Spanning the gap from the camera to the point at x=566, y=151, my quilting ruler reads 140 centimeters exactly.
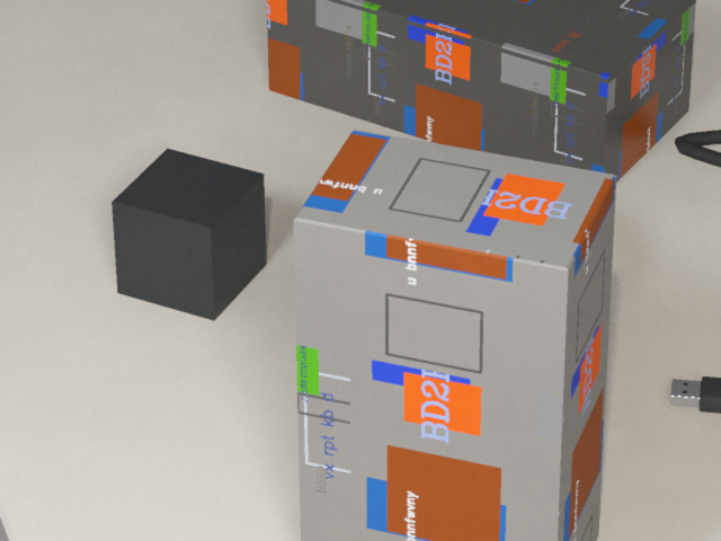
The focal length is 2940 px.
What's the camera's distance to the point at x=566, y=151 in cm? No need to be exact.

140 centimeters

